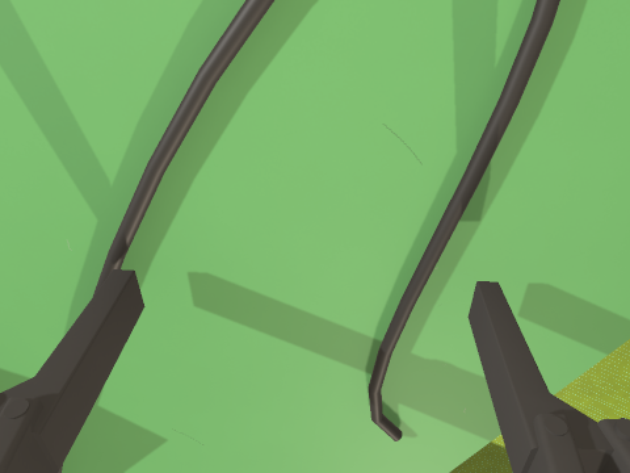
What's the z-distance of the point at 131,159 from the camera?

5.4 inches

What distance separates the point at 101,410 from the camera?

8.1 inches

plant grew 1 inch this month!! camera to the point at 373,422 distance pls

8 inches

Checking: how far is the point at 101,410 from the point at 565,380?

7.4 inches

